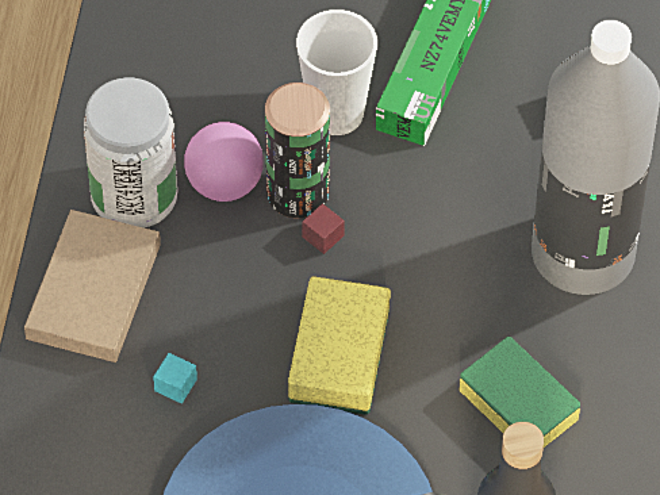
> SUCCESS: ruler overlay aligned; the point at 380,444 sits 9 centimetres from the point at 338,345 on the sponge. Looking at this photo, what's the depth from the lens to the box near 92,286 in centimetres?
Approximately 276 centimetres.
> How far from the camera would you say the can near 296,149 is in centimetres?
Approximately 272 centimetres.
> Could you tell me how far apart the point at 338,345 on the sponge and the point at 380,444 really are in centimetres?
9 centimetres.
